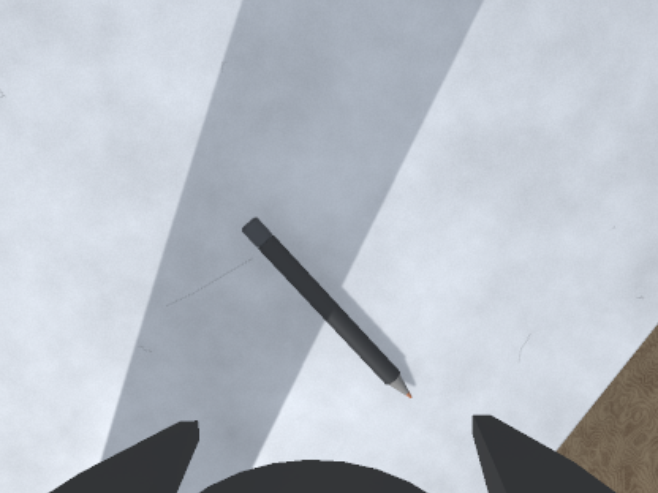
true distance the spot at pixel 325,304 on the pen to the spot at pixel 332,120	8.9 centimetres
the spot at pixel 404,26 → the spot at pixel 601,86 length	9.8 centimetres
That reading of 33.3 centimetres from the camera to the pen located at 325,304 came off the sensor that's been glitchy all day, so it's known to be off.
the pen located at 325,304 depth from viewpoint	33.2 centimetres
